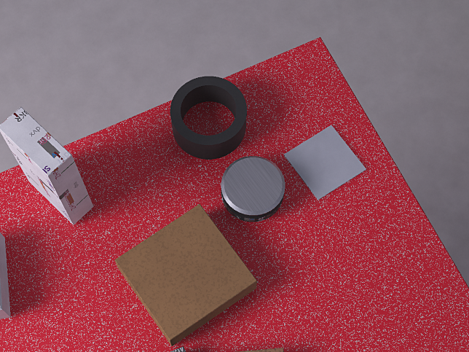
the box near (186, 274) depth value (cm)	106.5
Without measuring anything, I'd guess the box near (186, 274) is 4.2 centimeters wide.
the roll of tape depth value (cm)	116.9
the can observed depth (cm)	110.4
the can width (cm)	8.3
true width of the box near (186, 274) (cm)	13.5
